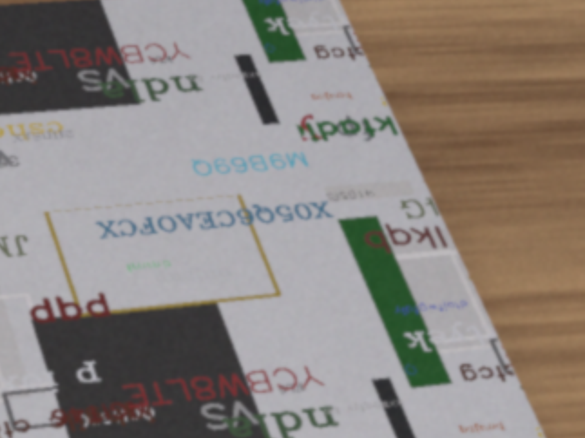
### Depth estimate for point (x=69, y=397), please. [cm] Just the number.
75

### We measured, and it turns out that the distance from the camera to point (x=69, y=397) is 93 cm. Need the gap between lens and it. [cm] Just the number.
93

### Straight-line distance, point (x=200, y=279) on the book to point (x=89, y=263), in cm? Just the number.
4

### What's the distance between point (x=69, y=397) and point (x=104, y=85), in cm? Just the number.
16

